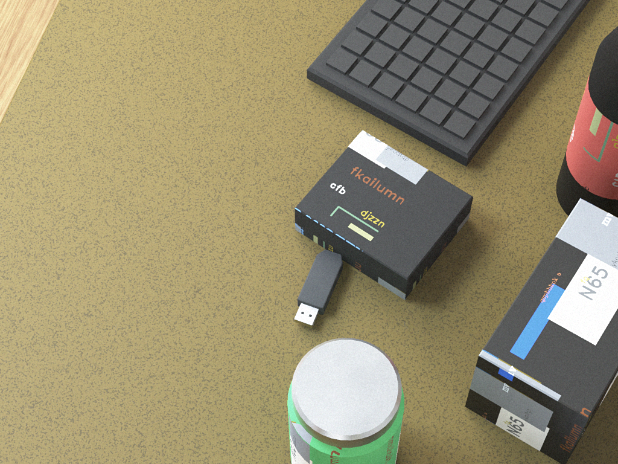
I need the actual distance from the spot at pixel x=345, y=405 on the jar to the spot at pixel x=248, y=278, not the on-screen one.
About 178 millimeters
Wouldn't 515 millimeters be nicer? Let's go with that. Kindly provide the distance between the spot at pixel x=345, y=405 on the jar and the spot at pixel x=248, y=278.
About 178 millimeters
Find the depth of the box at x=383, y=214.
About 793 millimeters
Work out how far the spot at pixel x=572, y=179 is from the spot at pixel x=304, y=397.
About 254 millimeters
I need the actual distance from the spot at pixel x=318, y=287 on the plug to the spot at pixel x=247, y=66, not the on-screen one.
About 188 millimeters
